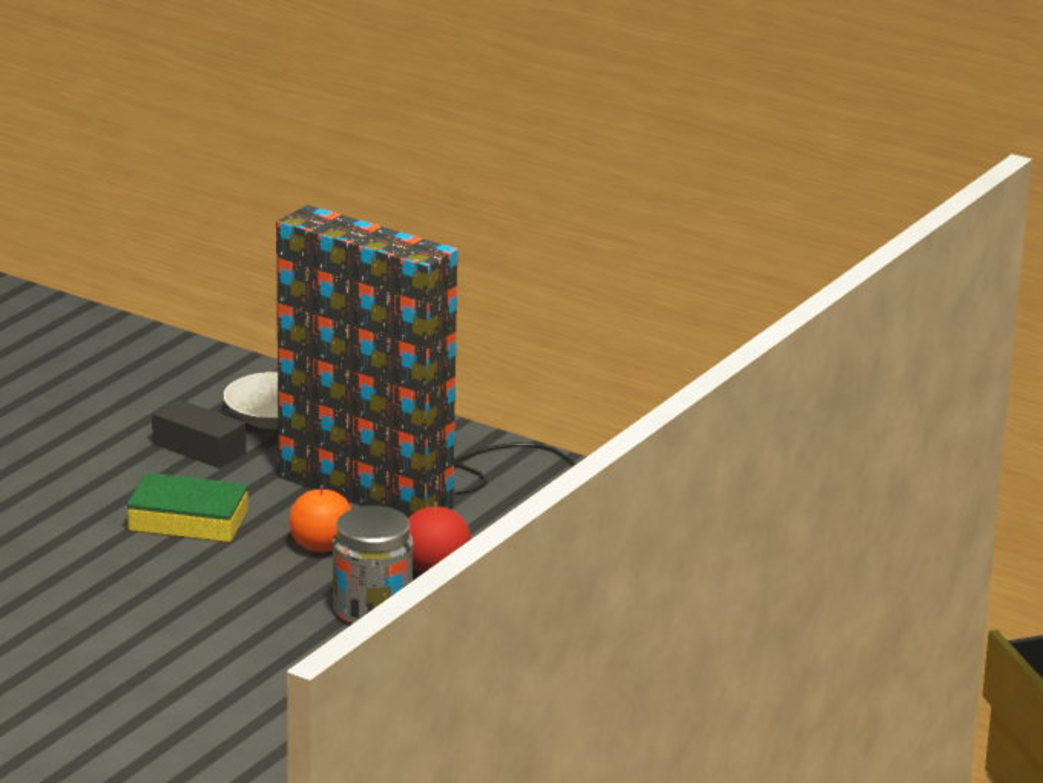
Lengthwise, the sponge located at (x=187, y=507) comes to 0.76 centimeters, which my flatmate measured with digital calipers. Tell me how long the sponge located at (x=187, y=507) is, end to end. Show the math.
0.76 centimeters can't be right, so I'll go by the picture.
Depth: about 367.3 cm
Edge pixels: (129, 500), (245, 513)
Apparent span = sqrt((245 - 129)^2 + (513 - 500)^2) = 117 px
Focal length: about 3620 px
Physical span = depth * apparent span / focal length = 367.3 * 117 / 3620 = 11.9 cm
